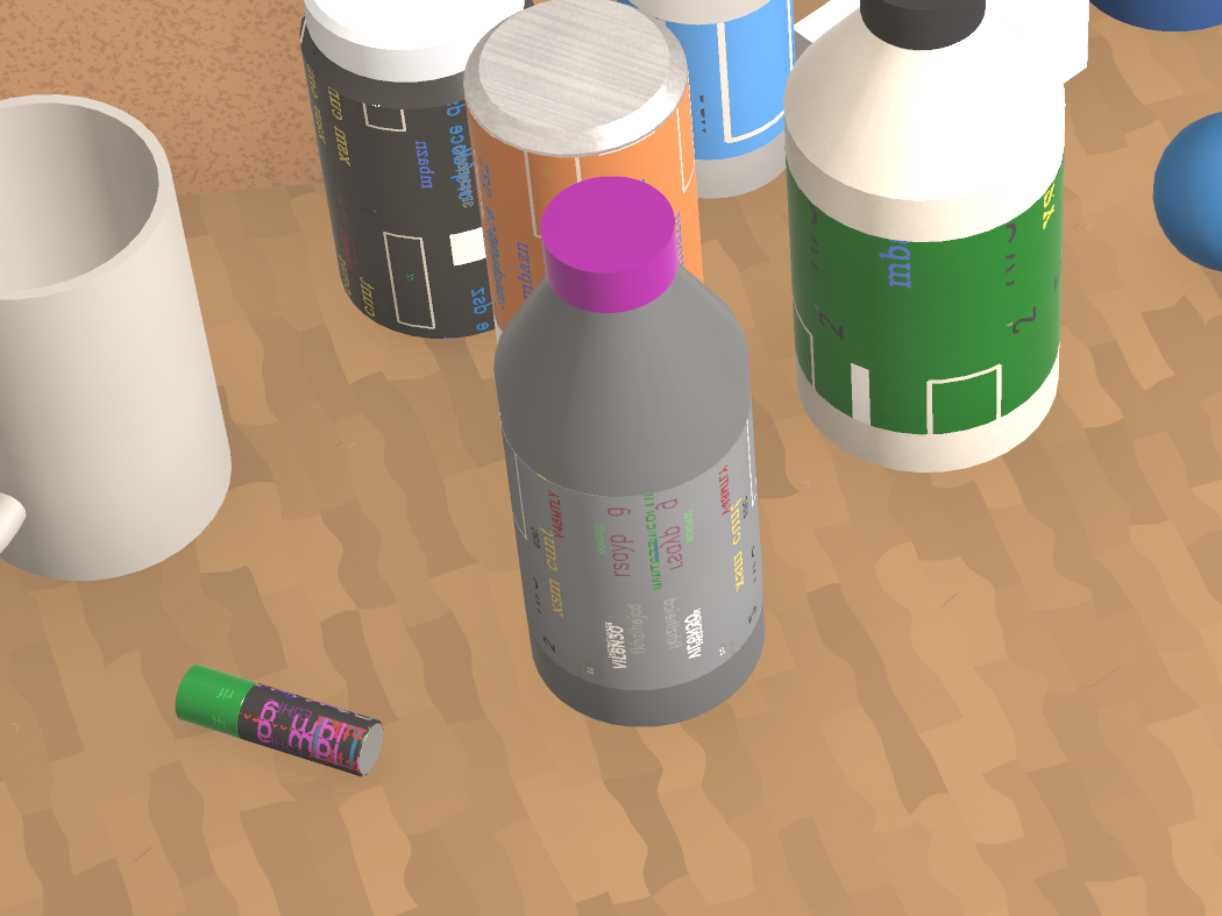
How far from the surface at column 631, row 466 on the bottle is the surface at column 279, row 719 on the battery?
about 4.9 inches
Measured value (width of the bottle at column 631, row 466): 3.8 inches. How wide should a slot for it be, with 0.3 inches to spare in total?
4.1 inches
